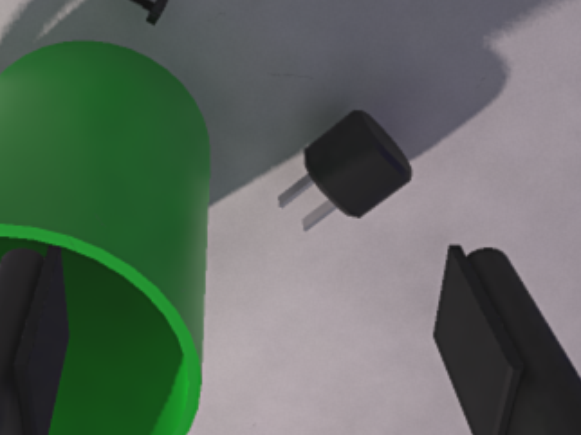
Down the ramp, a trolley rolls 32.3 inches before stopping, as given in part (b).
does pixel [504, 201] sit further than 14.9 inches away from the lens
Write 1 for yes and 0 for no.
0
